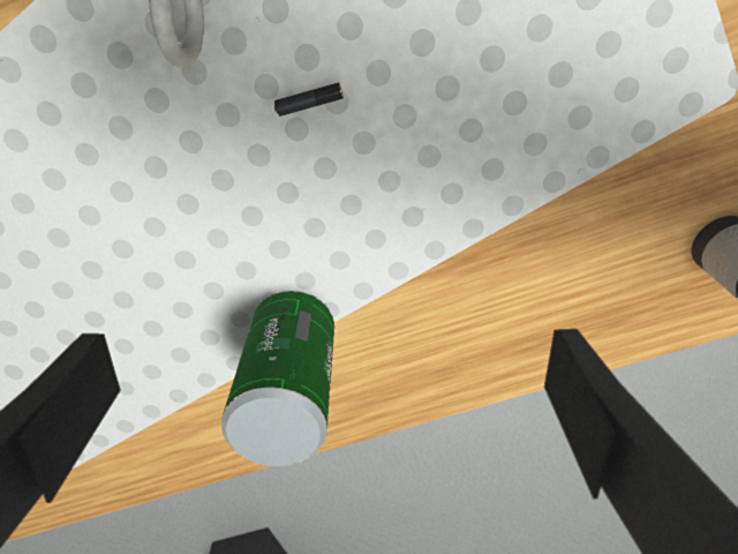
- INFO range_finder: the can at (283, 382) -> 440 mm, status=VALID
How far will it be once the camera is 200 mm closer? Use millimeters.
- 240 mm
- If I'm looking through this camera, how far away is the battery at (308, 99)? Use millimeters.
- 463 mm
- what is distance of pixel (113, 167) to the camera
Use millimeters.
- 505 mm
